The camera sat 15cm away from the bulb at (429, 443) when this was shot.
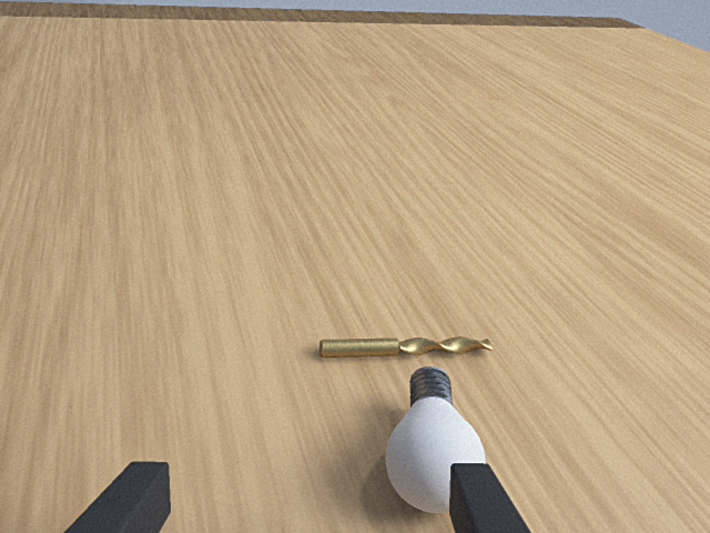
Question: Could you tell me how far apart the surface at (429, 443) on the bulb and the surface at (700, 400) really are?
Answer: 12.7cm

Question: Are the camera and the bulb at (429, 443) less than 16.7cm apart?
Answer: yes

